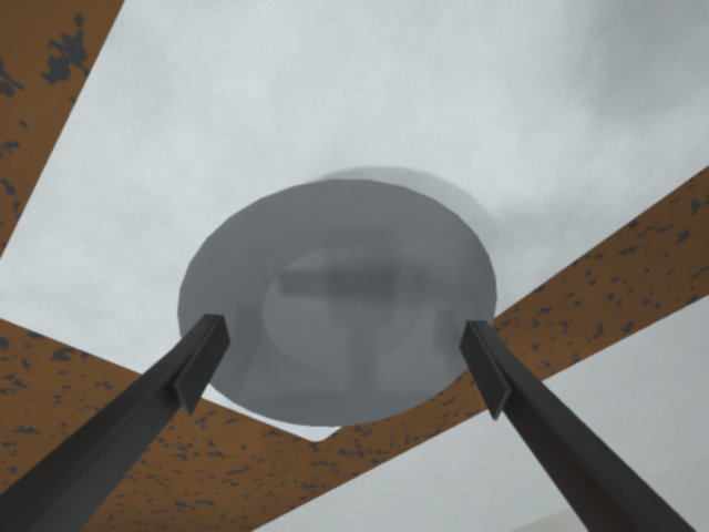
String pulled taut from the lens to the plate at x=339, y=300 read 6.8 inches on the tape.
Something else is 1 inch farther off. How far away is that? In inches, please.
7.8 inches
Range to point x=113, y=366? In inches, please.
about 7.3 inches
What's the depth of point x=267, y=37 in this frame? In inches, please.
about 4.3 inches
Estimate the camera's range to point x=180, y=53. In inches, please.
about 4.3 inches
